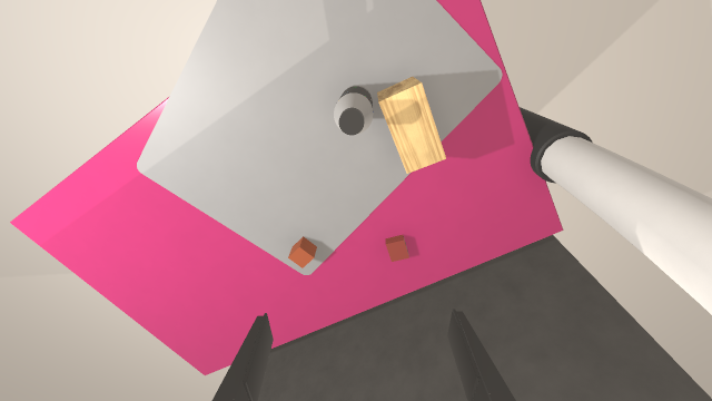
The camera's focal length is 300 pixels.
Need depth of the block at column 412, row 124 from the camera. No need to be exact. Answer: The depth is 41 cm.
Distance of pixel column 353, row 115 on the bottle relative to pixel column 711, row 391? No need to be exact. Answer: ~278 cm
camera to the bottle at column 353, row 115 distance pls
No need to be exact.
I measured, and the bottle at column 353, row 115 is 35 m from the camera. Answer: I think there's been a mix-up: it looks like 35 cm, not 35 m.
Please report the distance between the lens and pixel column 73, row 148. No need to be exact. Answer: Close to 122 cm.
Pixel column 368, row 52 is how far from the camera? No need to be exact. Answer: Pixel column 368, row 52 sits about 45 cm away.
